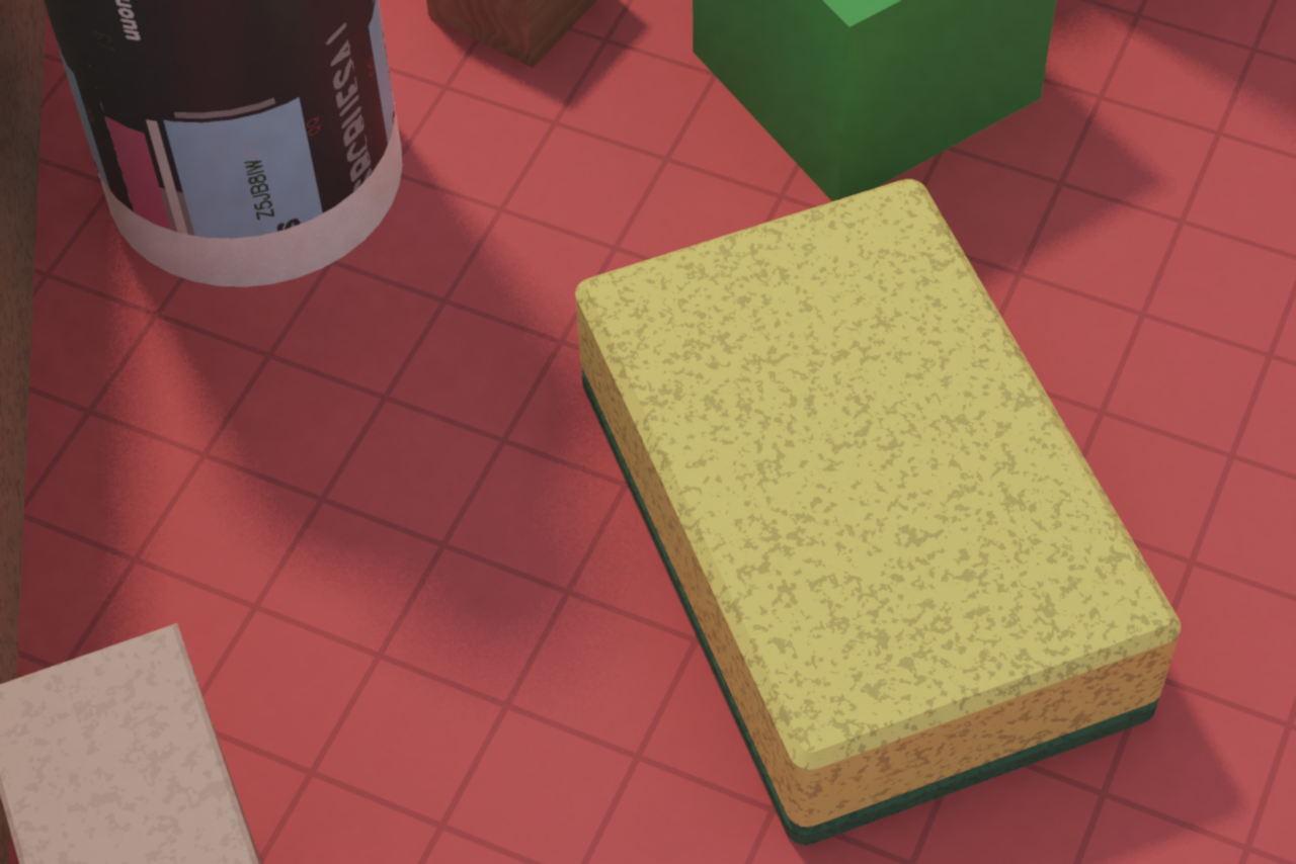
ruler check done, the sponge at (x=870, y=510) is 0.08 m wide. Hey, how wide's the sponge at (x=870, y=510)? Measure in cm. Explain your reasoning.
Physical span = 8.0 cm (your figure)
There's nothing to calculate: the width is 8.0 cm.
